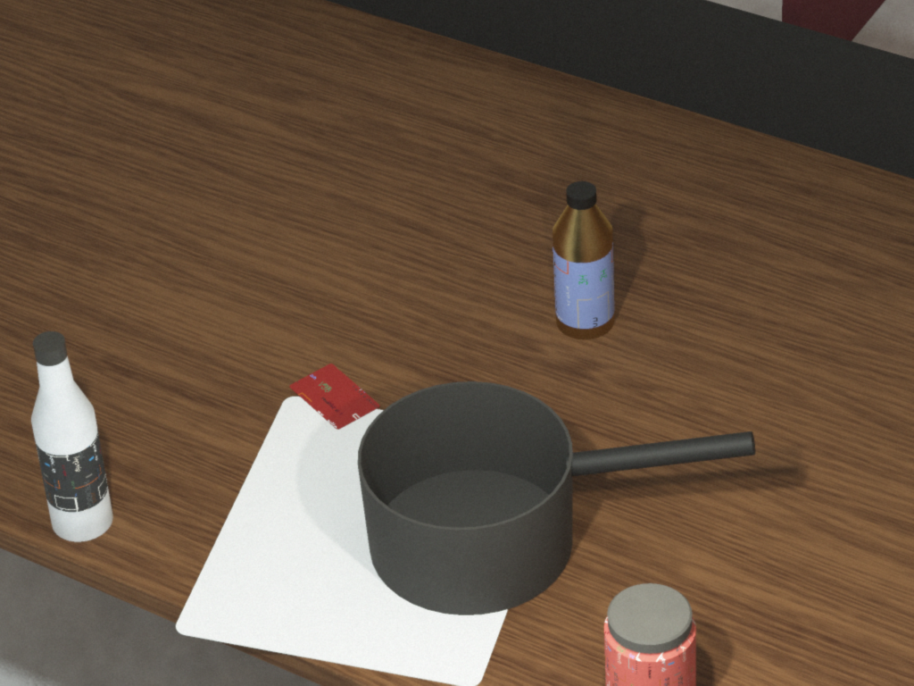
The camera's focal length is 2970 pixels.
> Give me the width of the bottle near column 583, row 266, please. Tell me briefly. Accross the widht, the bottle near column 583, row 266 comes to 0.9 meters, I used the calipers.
0.9 meters can't be right. It looks like about 0.06 meters.
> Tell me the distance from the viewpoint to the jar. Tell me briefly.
The jar sits about 2.57 meters away.
